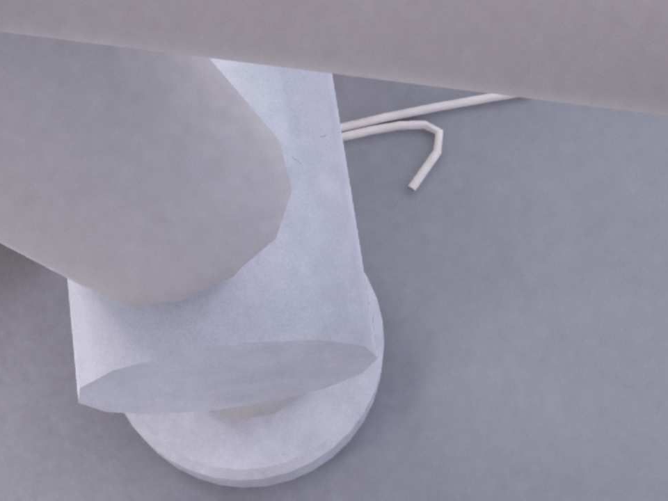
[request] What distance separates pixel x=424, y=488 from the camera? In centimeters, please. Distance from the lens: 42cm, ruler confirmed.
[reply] 42 cm
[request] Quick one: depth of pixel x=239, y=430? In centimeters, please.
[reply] approximately 40 cm
